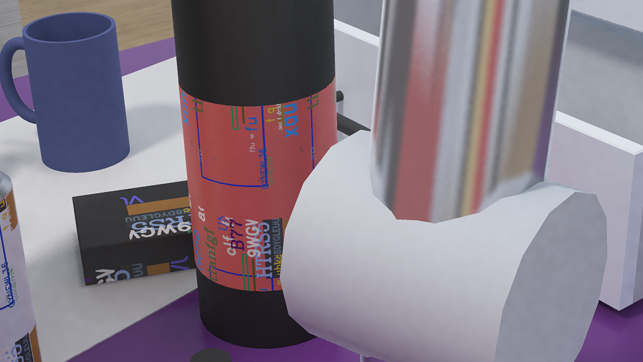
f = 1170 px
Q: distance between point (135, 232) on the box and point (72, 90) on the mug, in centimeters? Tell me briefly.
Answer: The distance is about 16.4 cm.
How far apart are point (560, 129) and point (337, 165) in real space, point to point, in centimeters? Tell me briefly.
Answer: The distance is about 22.3 cm.
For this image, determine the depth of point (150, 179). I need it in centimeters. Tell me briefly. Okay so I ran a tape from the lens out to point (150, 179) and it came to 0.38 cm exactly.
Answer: About 88.7 cm, going by the photo. Is 0.38 cm a typo?
